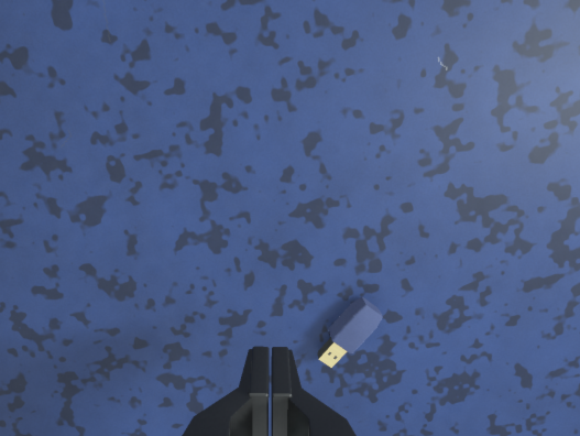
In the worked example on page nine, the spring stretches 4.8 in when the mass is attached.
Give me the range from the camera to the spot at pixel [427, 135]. 6.2 in.
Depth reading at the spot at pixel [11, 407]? 7 in.
